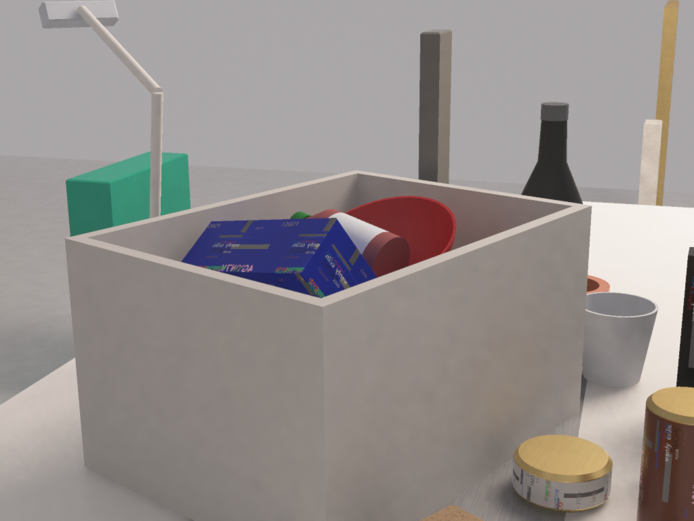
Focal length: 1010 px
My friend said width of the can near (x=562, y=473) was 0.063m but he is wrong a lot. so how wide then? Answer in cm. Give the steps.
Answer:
Distance: about 86.4 cm
Endpoints: (513, 471), (611, 475)
Size in pixels = sqrt((611 - 513)^2 + (475 - 471)^2) = 98 px
Physical size = distance * size in pixels / focal length = 86.4 * 98 / 1010 = 8.4 cm
